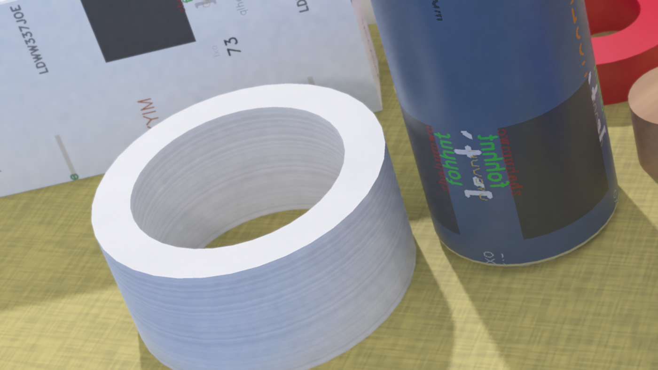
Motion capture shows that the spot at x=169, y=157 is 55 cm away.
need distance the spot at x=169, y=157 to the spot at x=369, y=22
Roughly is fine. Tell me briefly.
I get 15 cm.
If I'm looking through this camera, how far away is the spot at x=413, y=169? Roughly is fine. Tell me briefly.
Depth: 58 cm.
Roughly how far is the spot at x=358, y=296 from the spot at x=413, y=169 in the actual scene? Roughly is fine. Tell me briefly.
I get 9 cm.
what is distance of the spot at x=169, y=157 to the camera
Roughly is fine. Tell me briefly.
The stated value is 55 cm.
